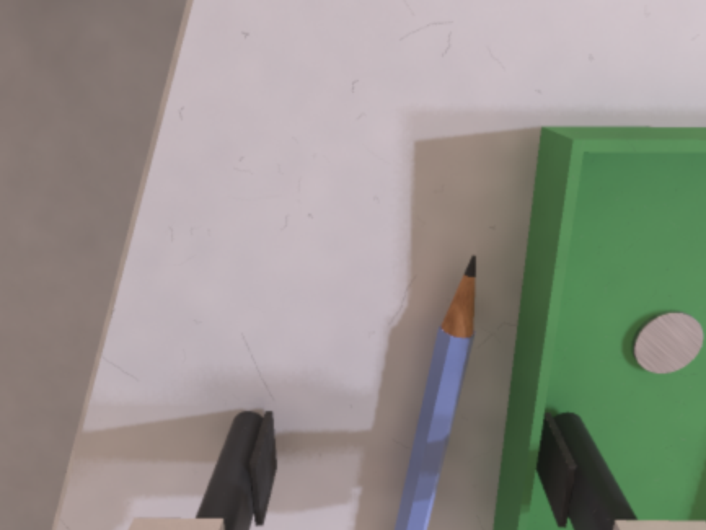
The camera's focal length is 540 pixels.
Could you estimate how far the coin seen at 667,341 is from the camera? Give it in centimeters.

About 15.7 cm.

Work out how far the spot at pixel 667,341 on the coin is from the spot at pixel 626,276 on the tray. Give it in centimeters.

Approximately 2.5 cm.

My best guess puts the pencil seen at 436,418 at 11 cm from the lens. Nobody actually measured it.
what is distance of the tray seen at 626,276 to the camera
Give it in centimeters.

The tray seen at 626,276 sits about 15.1 cm away.

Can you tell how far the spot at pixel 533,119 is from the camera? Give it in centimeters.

Depth: 13.8 cm.

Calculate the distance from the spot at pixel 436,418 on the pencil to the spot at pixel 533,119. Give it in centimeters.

Close to 8.9 cm.

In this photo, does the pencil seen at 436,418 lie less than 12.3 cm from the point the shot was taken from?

no

